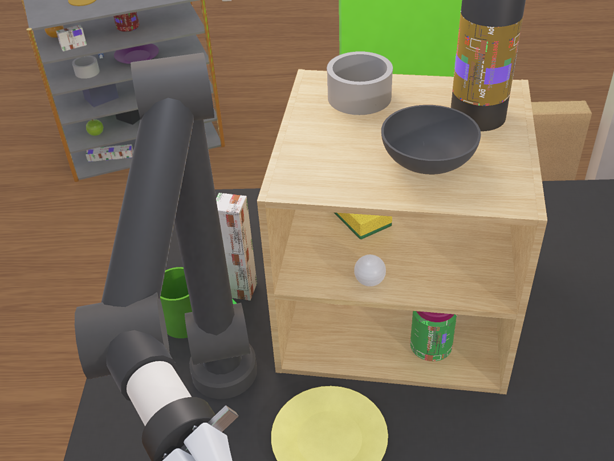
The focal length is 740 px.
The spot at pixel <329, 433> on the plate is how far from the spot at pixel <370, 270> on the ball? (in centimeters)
Approx. 24 cm

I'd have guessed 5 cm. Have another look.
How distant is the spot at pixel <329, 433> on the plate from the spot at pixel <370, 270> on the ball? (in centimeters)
Approx. 24 cm

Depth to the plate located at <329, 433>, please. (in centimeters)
Approx. 102.4 cm

